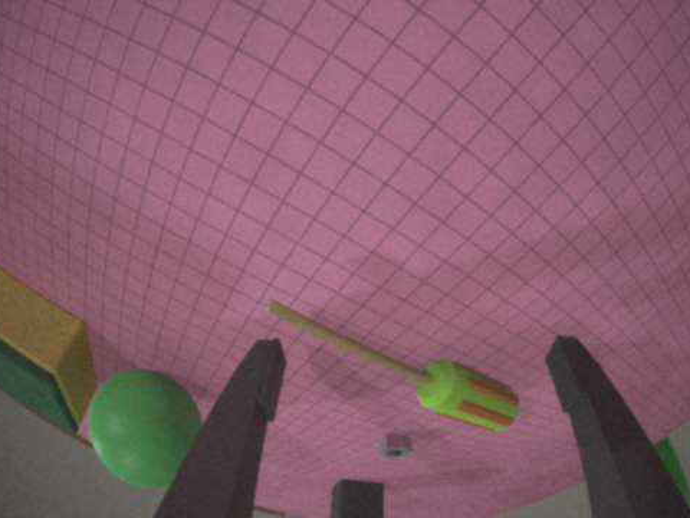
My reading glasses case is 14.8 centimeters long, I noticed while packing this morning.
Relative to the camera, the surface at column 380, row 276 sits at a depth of 10.4 centimeters.
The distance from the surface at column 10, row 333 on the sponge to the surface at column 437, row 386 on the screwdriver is 18.3 centimeters.
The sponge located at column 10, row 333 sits 10.2 centimeters from the camera.
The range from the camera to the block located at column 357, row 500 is 21.5 centimeters.
